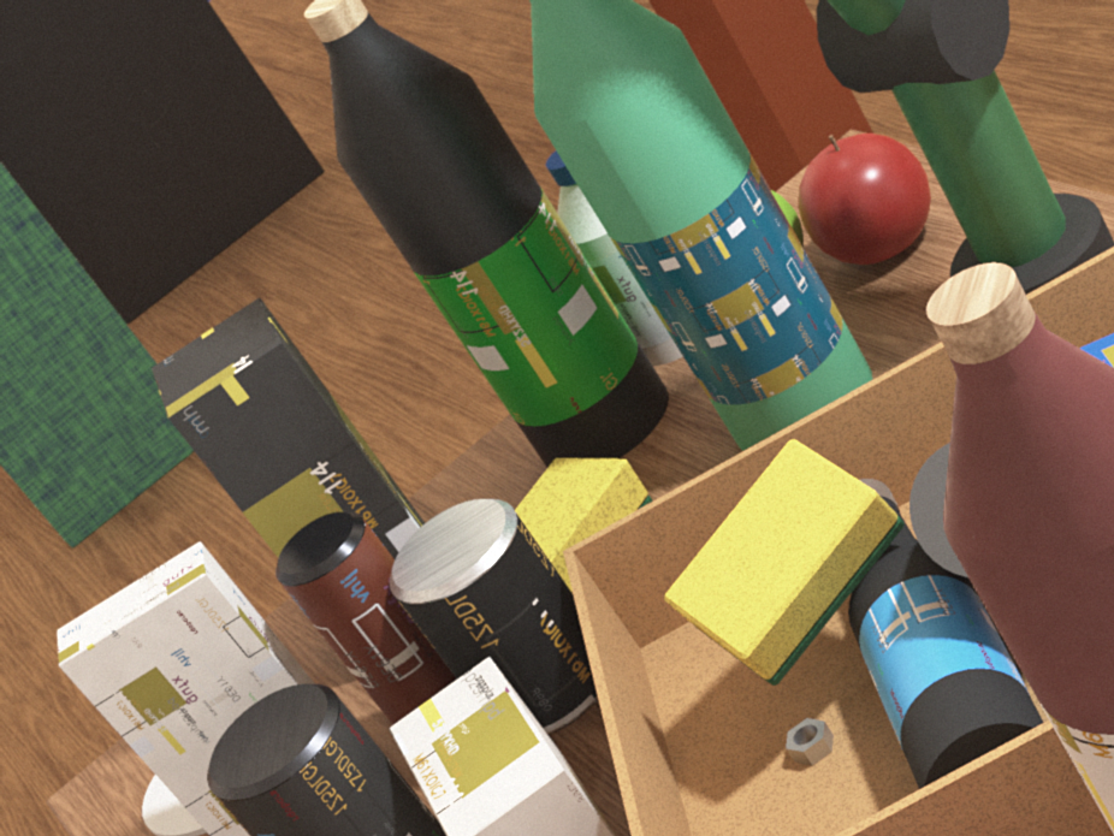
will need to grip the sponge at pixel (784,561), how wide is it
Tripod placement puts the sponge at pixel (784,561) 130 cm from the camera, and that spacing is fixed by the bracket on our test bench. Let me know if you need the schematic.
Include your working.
Distance: about 130.0 cm (from the question)
Opposite edges: (730, 515), (841, 603)
Apparent size = sqrt((841 - 730)^2 + (603 - 515)^2) = 142 px
Focal length: about 2310 px
Real size = distance * apparent size / focal length = 130.0 * 142 / 2310 = 8.0 cm
